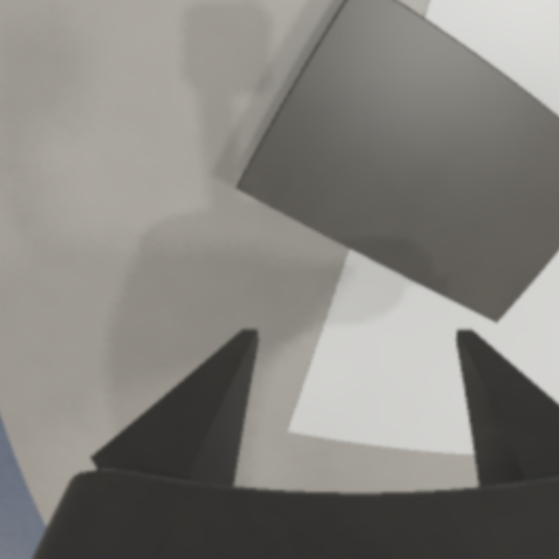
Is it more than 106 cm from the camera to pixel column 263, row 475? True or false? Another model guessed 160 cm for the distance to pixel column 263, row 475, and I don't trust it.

False.

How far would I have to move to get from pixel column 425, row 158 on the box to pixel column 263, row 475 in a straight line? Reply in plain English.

The segment joining pixel column 425, row 158 on the box and pixel column 263, row 475 has a length of 26 cm.

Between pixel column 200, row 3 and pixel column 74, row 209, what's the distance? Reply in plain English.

Measured point to point, pixel column 200, row 3 and pixel column 74, row 209 are 12 cm apart.

